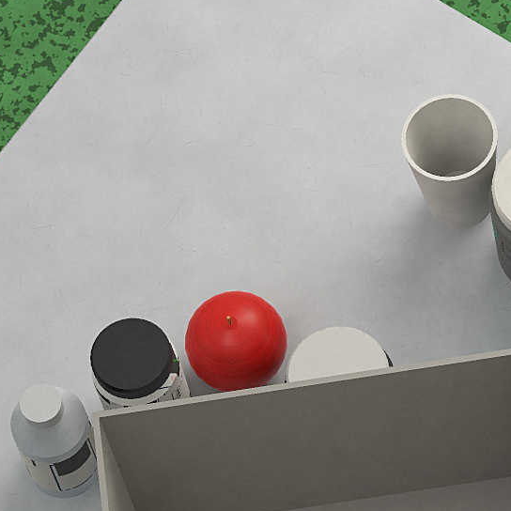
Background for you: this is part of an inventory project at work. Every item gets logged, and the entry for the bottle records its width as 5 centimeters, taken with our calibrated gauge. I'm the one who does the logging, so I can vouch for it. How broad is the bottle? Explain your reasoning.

Physical span ≈ 5.0 cm (as stated)
Answer: 5.0 cm
